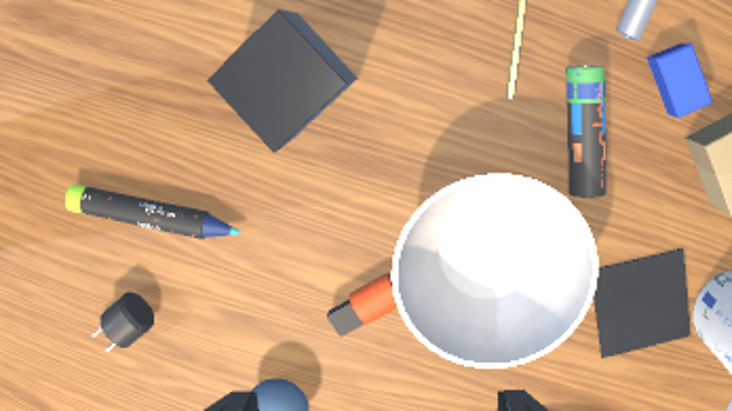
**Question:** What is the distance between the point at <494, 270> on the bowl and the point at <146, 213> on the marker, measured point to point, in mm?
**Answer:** 203 mm

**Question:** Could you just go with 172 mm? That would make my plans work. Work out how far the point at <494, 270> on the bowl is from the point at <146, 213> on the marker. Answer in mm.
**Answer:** 203 mm

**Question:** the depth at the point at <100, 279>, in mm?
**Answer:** 396 mm

